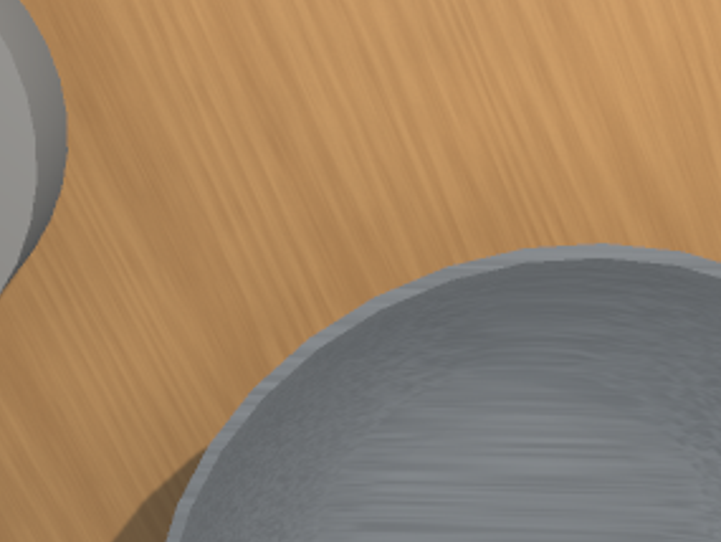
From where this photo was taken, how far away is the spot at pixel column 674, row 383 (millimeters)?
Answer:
284mm
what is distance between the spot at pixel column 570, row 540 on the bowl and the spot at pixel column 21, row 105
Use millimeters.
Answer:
181mm
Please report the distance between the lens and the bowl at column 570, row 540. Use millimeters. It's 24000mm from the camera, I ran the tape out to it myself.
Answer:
About 300mm, going by the photo. Is 24000mm a typo?
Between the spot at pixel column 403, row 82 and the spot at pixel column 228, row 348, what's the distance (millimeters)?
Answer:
78mm
